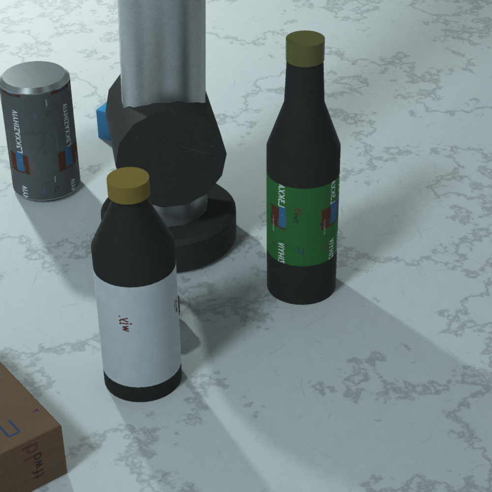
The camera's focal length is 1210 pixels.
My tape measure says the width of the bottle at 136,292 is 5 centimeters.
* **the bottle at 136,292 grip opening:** 5 centimeters
